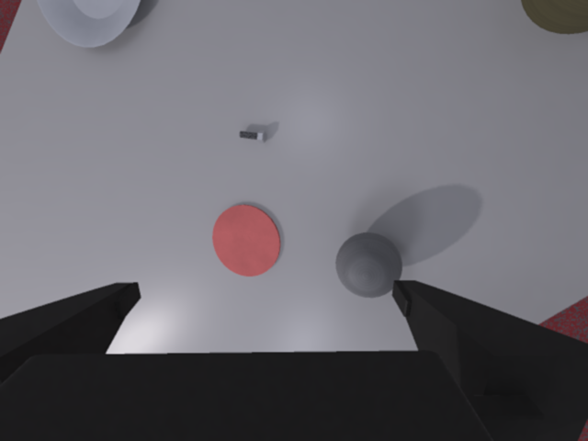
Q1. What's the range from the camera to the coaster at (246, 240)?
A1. Approx. 377 mm.

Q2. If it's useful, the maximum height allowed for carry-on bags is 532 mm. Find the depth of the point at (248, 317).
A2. Approx. 402 mm.

